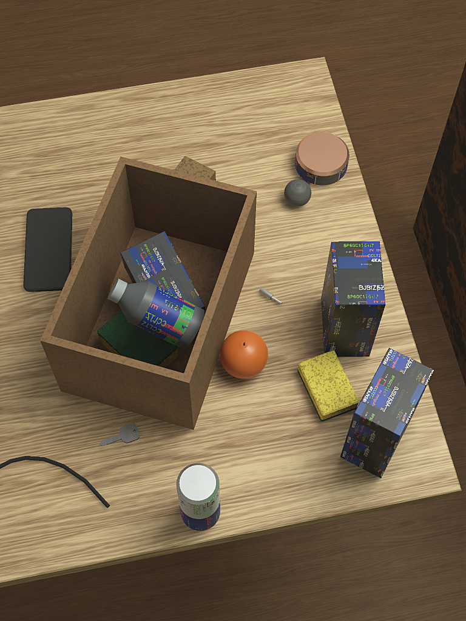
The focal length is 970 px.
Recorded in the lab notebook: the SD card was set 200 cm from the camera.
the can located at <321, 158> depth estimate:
153.4 cm
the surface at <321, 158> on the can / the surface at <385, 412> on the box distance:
50 cm
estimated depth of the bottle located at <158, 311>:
125.7 cm
